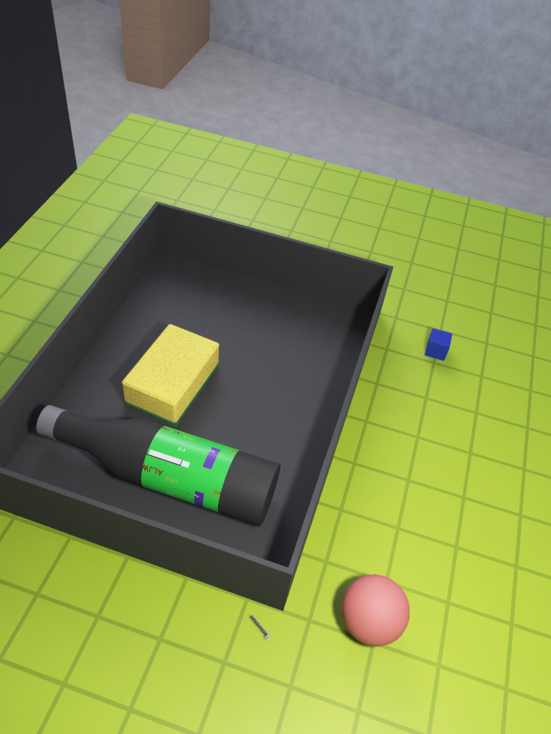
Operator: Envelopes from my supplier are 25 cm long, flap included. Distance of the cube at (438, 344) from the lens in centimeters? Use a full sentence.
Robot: The z-distance from the camera to the cube at (438, 344) is 78 cm.
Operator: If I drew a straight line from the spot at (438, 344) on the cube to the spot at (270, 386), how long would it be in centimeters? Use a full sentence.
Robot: The segment joining the spot at (438, 344) on the cube and the spot at (270, 386) has a length of 20 cm.
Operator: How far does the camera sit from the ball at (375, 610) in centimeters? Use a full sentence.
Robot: The ball at (375, 610) has a depth from the camera of 54 cm.
